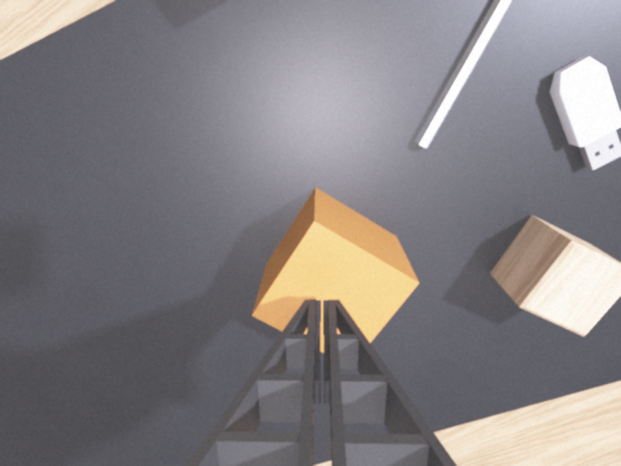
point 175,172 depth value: 16.6cm
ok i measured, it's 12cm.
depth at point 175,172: 12cm
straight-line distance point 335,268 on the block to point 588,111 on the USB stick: 8cm
